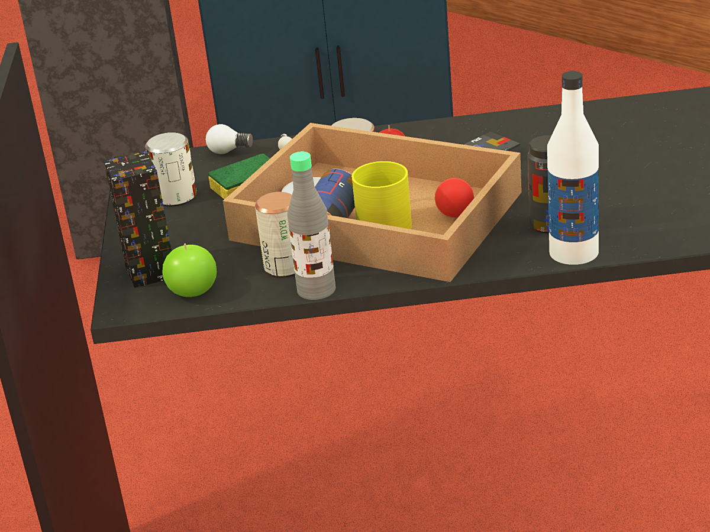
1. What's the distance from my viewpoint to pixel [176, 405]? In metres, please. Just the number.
3.53
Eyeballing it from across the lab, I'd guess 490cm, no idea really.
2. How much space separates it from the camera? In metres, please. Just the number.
3.53
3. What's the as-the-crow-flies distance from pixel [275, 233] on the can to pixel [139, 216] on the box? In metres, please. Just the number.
0.21
